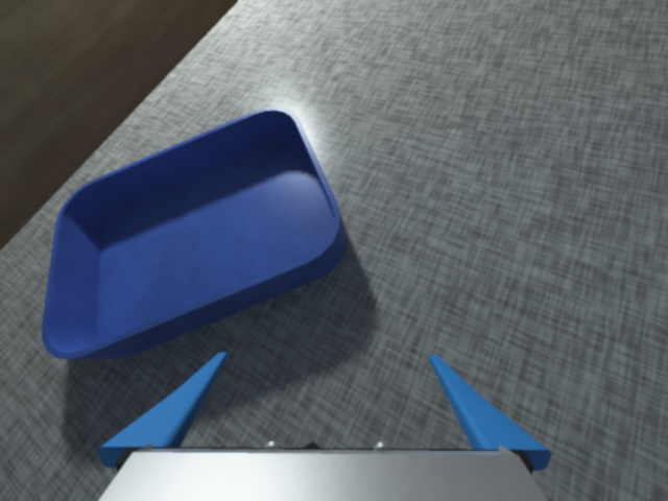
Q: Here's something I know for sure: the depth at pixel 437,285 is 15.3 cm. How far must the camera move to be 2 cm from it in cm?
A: Going by the figure you gave, it's 13.3 cm.
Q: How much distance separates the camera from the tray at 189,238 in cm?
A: The depth is 19.5 cm.
